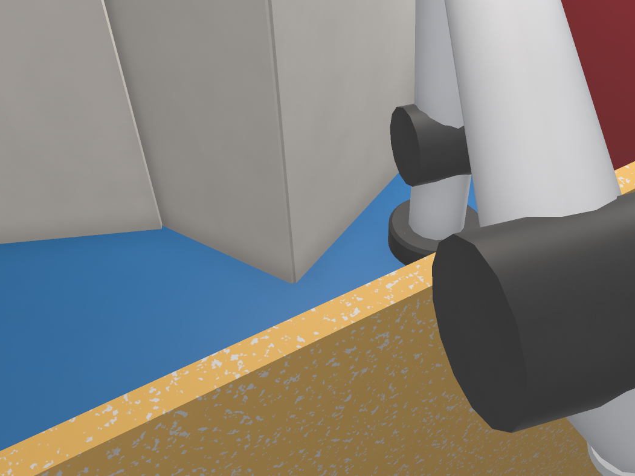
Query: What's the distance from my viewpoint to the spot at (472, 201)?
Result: 836 mm
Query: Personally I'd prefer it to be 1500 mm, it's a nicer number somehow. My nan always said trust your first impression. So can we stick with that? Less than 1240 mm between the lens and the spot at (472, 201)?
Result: yes
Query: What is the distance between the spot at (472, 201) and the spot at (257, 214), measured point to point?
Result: 301 mm
